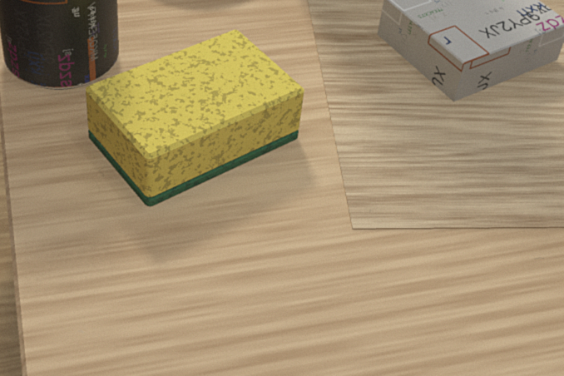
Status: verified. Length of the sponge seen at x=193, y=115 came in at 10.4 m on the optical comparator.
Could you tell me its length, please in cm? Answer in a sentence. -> I think there's been a mix-up: it looks like 10.4 cm, not 10.4 m.
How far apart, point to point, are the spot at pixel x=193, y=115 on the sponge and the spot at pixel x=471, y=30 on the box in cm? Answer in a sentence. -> I get 18 cm.
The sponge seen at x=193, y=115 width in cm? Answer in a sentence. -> I'd estimate 6.9 cm.
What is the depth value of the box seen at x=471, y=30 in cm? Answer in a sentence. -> I'd say 54.6 cm.
